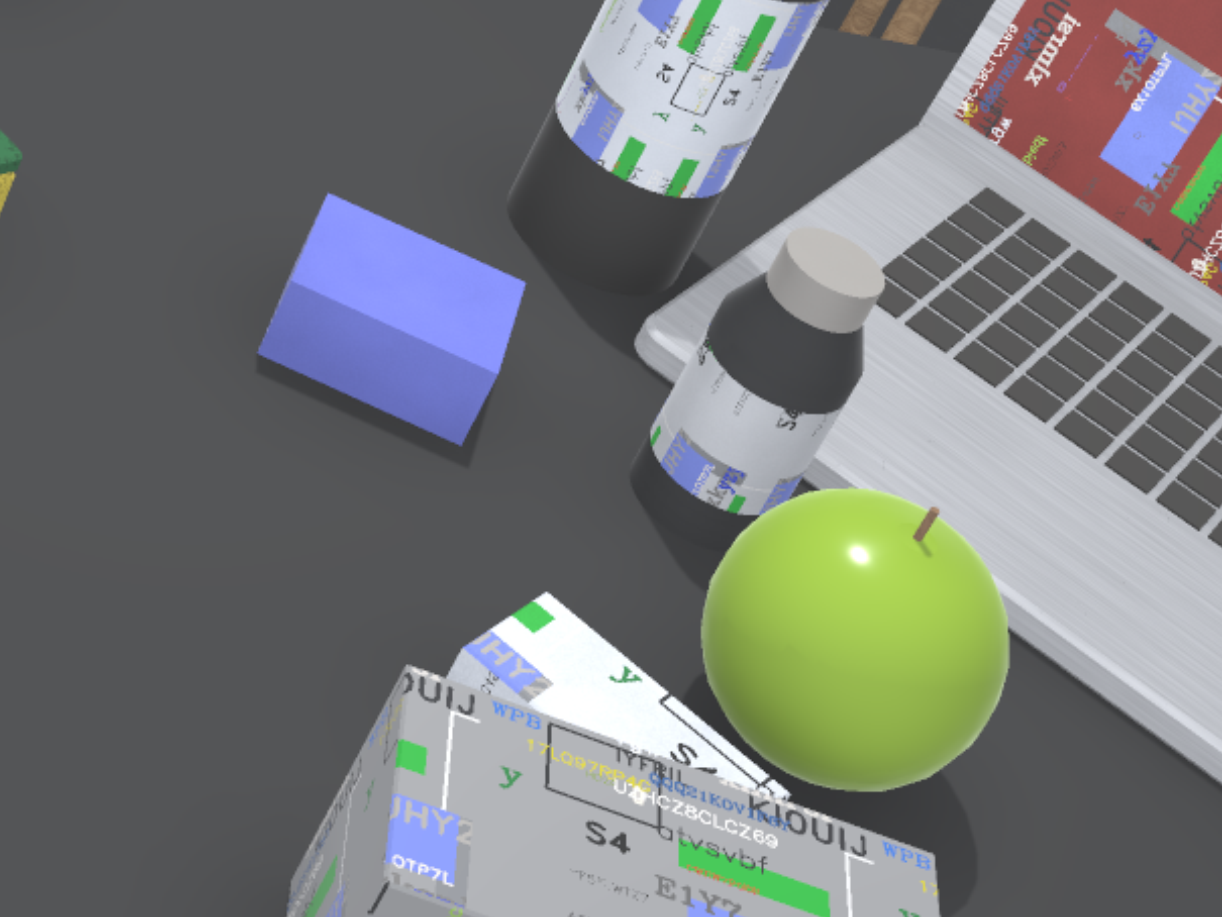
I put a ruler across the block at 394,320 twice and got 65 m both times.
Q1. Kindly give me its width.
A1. About 65 mm, going by the photo. Is 65 m a typo?

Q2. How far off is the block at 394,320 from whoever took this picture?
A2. 939 mm

